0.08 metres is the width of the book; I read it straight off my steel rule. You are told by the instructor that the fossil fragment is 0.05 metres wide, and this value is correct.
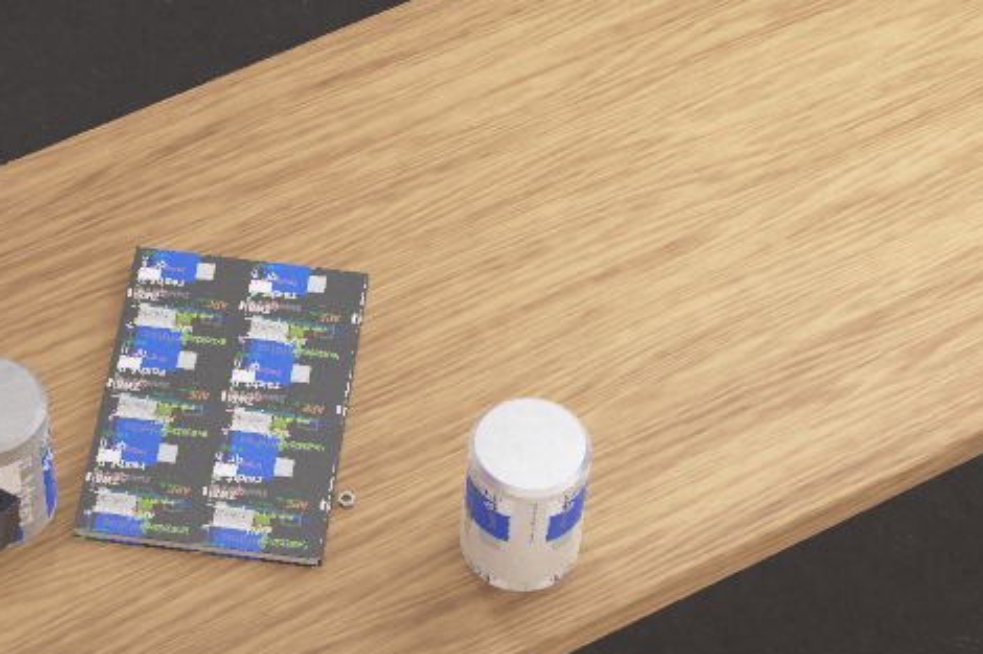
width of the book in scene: 0.08 metres.
